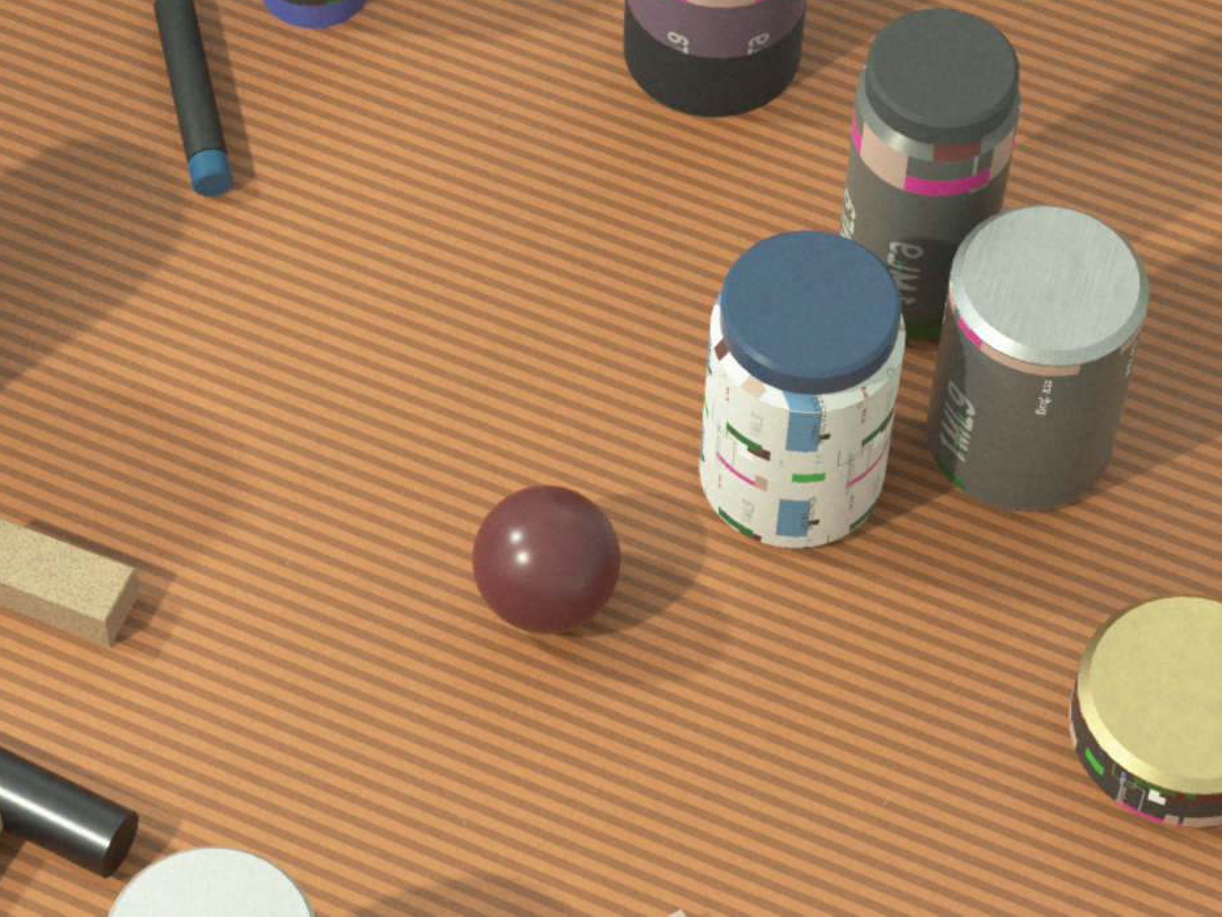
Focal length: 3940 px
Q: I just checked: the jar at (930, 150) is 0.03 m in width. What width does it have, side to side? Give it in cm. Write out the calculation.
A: True size ≈ 3.0 cm, as given
Answer: 3.0 cm
